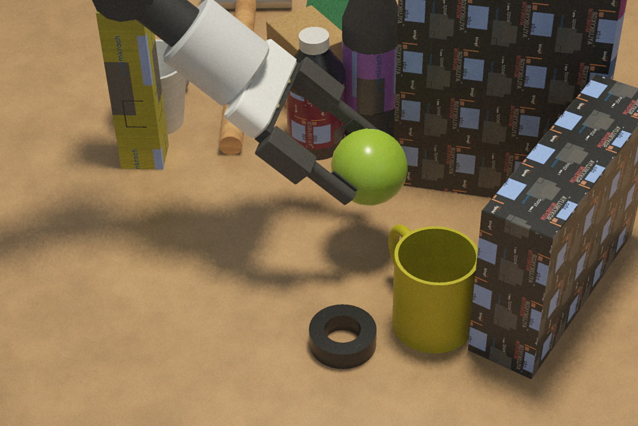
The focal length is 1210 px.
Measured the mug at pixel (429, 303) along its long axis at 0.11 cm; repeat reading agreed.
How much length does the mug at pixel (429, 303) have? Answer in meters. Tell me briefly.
About 0.11 metres, going by the photo. Is 0.11 cm a typo?

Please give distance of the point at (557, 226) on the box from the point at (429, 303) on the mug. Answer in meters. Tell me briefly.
0.14 metres

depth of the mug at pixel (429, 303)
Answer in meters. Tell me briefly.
Estimated at 1.017 metres.

